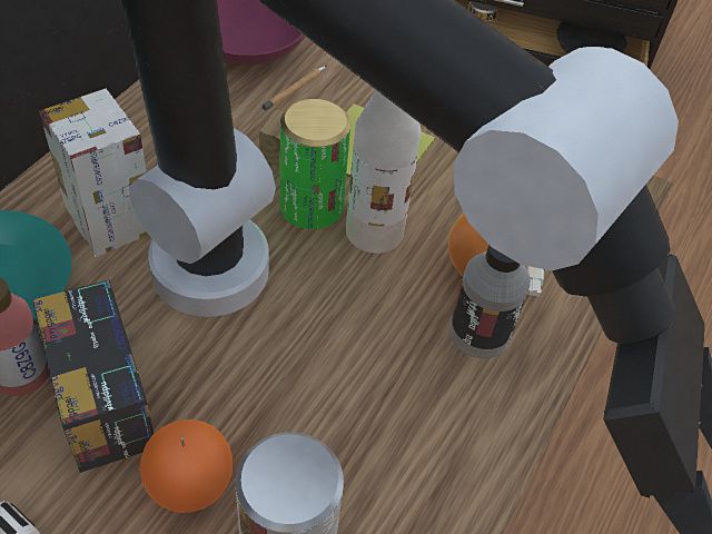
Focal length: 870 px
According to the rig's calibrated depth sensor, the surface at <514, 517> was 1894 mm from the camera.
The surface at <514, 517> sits 1894 mm from the camera.
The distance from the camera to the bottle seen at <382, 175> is 914 mm.
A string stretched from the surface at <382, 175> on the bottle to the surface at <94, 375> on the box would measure 354 mm.
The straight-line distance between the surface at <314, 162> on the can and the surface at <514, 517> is 1227 mm.
